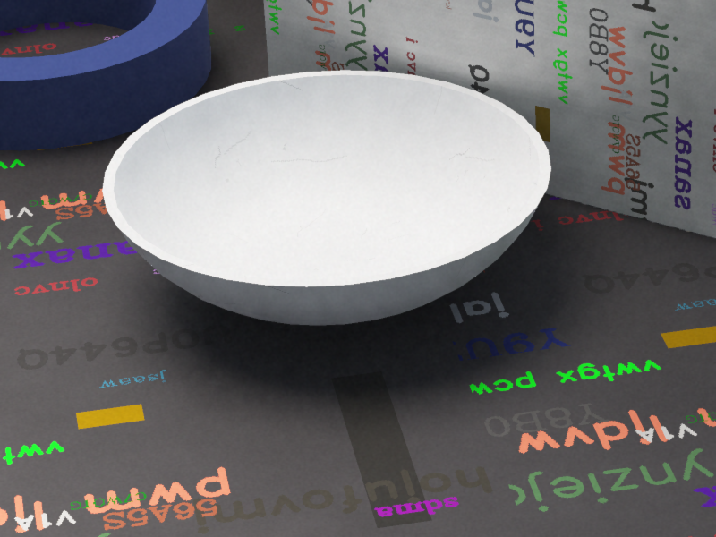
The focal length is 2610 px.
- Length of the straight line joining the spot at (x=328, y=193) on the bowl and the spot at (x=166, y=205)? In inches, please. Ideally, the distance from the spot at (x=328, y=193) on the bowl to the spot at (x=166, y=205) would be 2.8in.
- That's roughly 2in.
